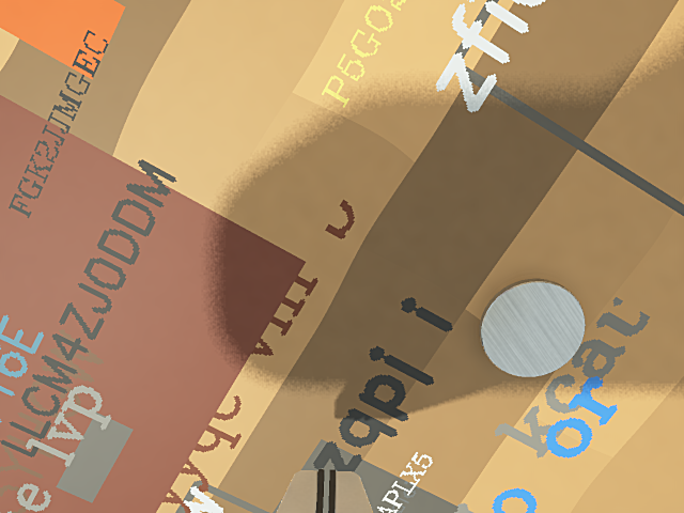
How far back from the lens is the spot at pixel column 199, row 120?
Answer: The depth at the spot at pixel column 199, row 120 is 121 millimeters.
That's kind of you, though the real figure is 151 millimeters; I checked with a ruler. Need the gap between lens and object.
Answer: The spot at pixel column 199, row 120 is at a depth of 151 millimeters.
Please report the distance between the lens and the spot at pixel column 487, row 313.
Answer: The camera sees the spot at pixel column 487, row 313 at a depth of 165 millimeters.
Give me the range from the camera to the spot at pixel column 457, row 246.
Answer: The distance between the lens and the spot at pixel column 457, row 246 is 162 millimeters.
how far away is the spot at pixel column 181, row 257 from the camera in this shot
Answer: The spot at pixel column 181, row 257 is at a depth of 161 millimeters.
